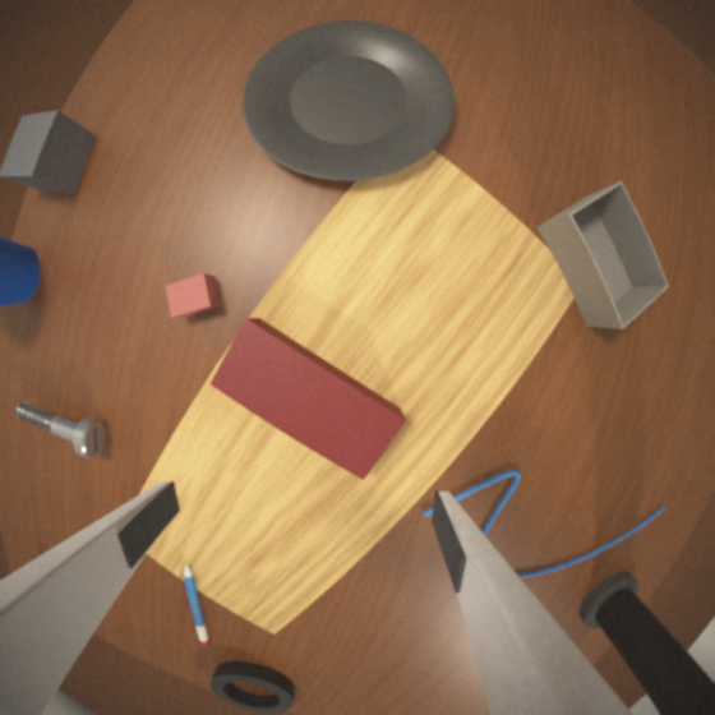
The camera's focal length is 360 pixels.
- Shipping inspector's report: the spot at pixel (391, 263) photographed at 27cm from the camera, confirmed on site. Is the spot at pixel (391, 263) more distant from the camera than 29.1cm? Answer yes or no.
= no
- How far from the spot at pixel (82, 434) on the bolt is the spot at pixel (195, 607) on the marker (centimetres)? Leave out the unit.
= 22.2
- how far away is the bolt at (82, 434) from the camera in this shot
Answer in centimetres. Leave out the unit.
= 24.7
